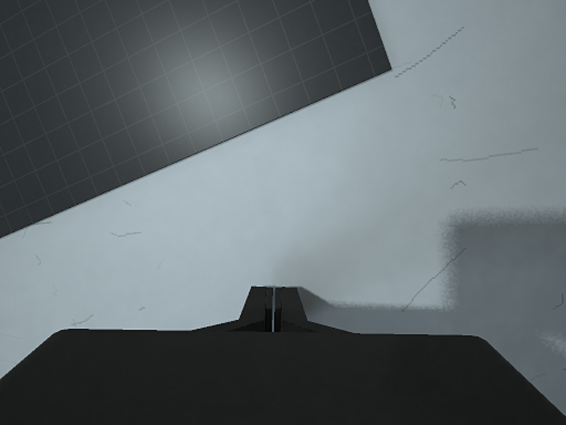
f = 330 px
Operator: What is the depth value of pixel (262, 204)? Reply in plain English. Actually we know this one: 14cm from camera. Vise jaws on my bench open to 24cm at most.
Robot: The answer is 14cm.
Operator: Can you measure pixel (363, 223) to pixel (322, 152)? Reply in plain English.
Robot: It comes to 3.3cm.
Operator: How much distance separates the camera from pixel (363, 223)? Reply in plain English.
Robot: The camera is 13.4cm from pixel (363, 223).
